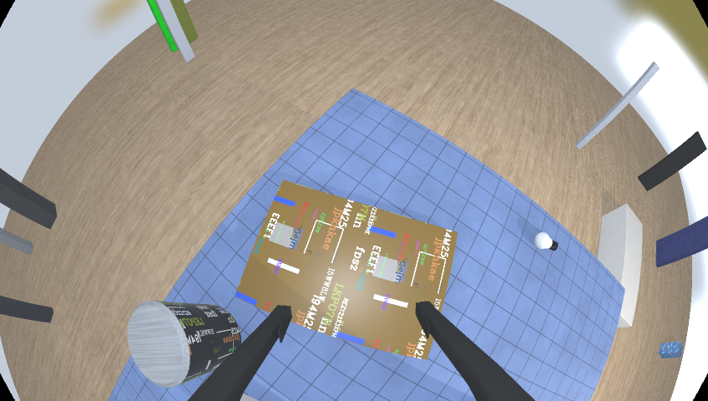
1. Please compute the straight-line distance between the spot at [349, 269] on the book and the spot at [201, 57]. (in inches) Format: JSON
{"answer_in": 92.3}
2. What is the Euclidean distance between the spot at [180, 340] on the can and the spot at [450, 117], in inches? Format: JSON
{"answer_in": 60.8}
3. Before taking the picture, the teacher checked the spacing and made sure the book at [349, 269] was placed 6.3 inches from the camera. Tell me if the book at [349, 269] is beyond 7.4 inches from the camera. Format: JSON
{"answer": false}
